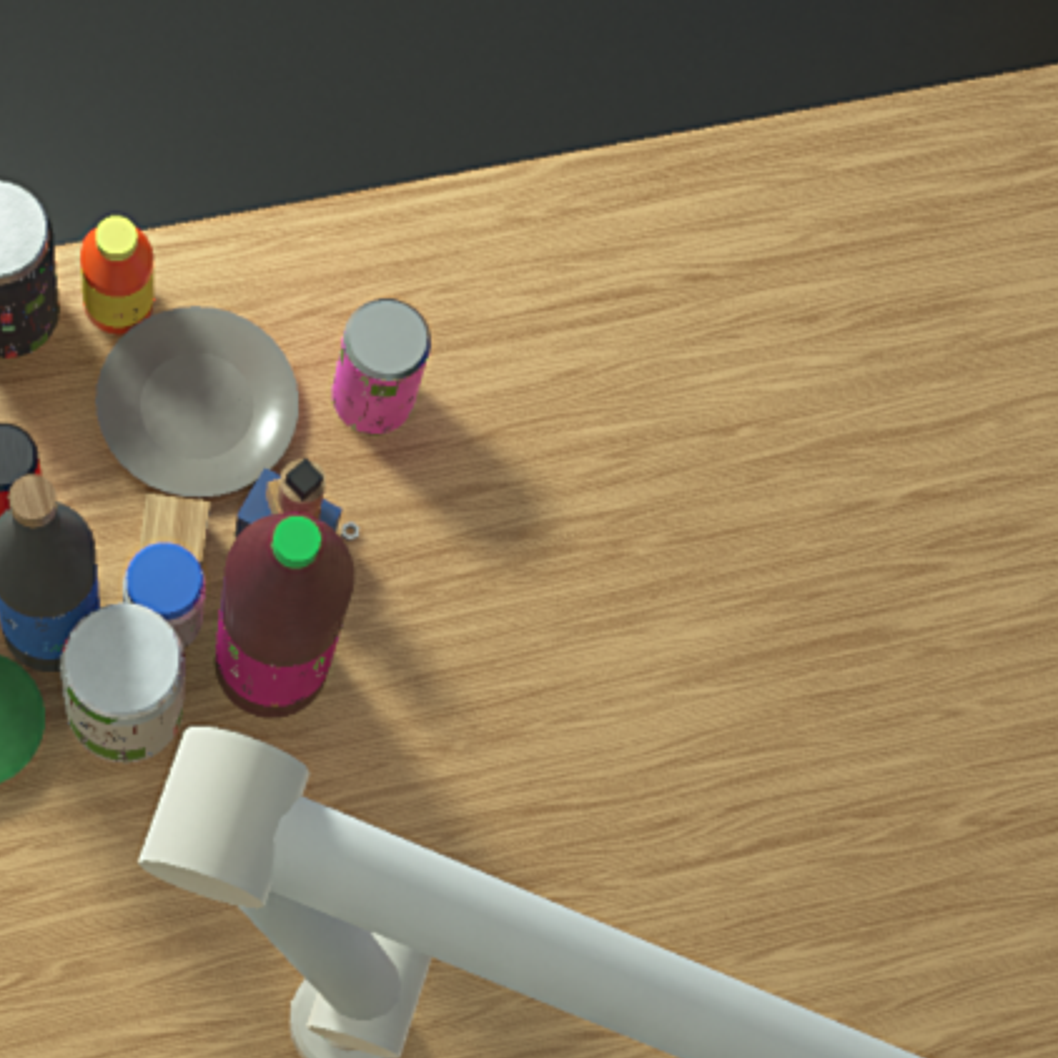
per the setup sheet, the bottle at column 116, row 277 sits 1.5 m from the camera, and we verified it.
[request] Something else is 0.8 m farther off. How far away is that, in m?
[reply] It works out to 2.3 m.
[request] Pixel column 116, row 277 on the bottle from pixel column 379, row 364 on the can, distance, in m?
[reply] I get 0.19 m.
